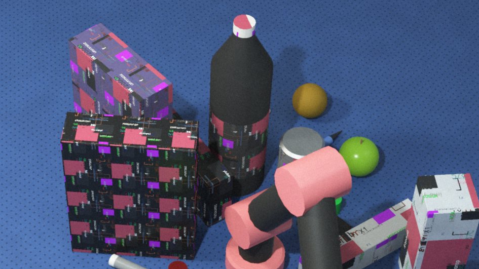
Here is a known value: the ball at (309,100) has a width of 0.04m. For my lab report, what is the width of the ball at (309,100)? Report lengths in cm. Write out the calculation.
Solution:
Physical span = 4.0 cm (given)
There's nothing to calculate: the width is 4.0 cm.
